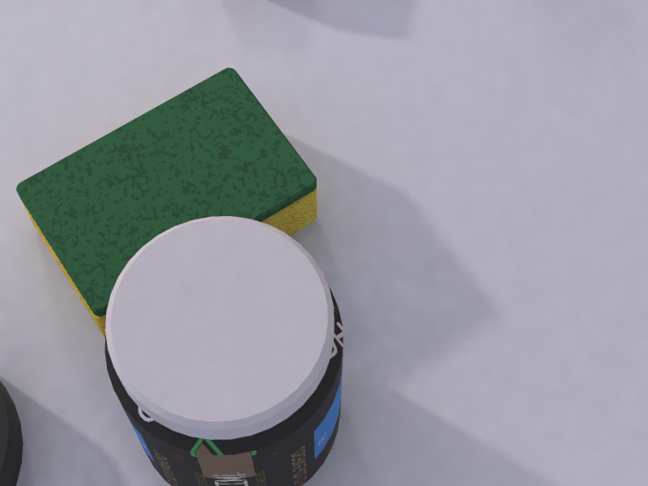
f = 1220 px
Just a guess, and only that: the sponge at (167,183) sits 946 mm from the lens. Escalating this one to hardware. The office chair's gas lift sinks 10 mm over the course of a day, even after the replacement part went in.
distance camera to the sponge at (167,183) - 484 mm
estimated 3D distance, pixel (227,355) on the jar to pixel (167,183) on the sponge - 123 mm
